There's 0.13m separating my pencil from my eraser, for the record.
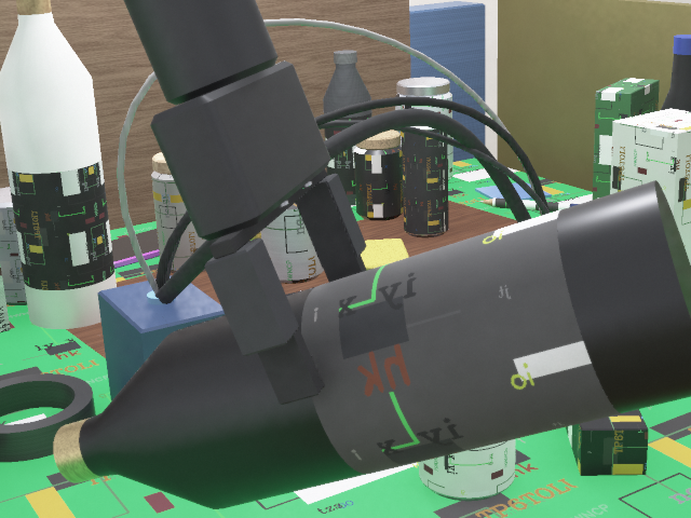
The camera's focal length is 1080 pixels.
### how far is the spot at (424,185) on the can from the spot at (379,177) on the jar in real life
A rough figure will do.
0.09m

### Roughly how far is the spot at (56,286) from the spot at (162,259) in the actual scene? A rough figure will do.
0.26m

